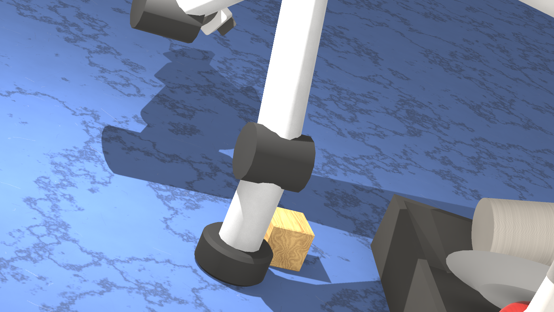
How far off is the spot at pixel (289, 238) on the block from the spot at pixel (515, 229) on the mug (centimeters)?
27.5
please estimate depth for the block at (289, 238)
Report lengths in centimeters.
123.1
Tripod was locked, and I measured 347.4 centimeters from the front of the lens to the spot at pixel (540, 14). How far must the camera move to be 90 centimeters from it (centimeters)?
257.4
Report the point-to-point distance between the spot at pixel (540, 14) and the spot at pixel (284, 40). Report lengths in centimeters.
248.4
